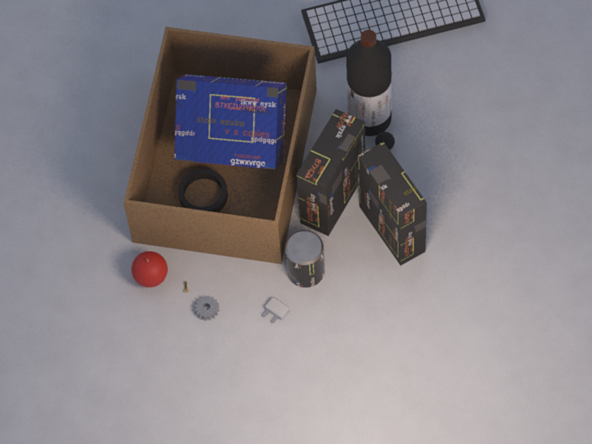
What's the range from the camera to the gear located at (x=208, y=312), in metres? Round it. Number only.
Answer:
4.5
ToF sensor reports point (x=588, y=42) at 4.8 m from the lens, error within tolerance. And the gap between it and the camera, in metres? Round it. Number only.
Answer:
4.8
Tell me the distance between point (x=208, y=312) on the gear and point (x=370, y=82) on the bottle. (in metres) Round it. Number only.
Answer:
0.5
